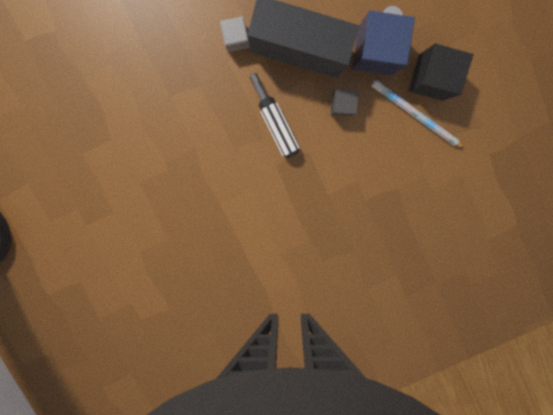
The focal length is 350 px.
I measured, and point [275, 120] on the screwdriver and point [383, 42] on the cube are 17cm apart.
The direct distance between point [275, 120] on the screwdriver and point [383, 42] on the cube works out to 17cm.
